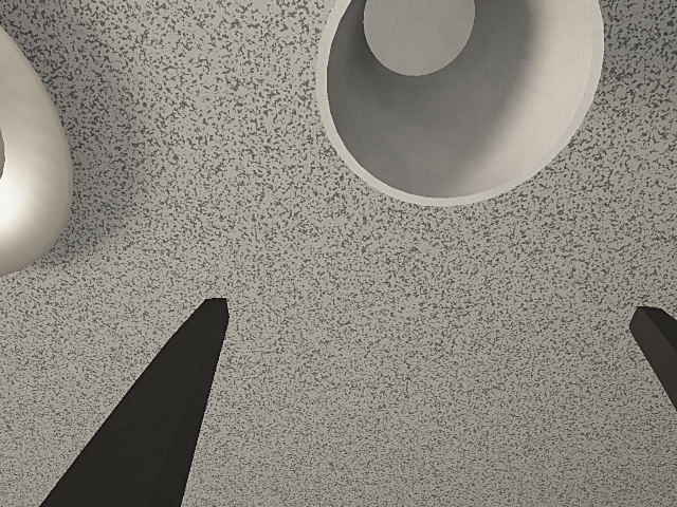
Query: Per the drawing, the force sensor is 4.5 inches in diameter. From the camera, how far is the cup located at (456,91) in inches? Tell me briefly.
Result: The range from the camera to the cup located at (456,91) is 8.1 inches.
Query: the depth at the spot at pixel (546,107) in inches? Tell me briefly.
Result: The distance between the lens and the spot at pixel (546,107) is 6.1 inches.
